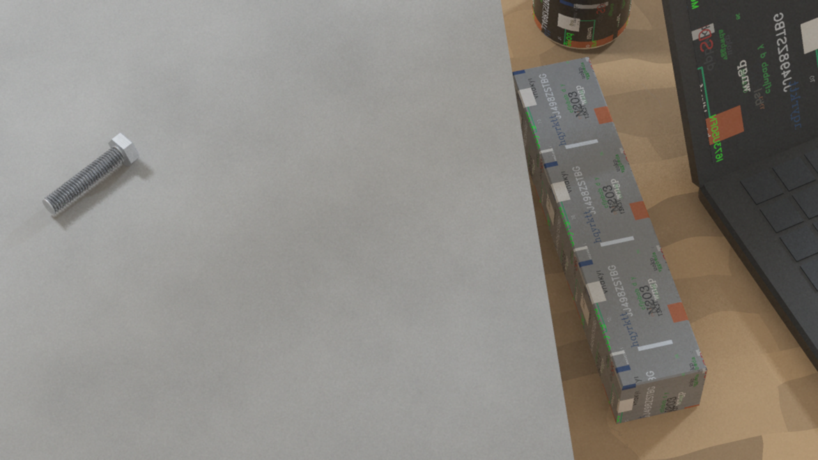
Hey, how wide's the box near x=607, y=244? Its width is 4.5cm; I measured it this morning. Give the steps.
True span: about 4.5 cm (from the question)
Answer: 4.5 cm
